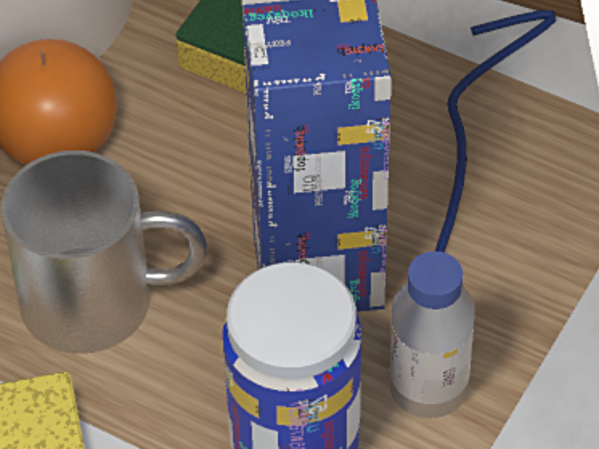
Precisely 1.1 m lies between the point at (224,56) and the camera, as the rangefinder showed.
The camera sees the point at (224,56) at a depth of 1.1 m.
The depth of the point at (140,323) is 1 m.
